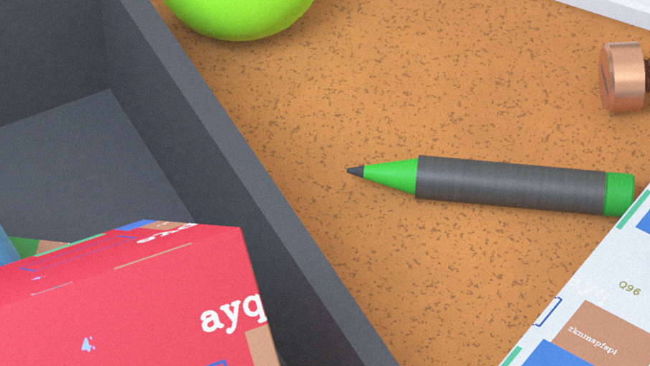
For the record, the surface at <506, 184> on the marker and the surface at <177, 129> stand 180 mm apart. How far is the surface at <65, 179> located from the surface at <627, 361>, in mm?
326 mm

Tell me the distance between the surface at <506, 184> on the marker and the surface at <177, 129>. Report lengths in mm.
180 mm

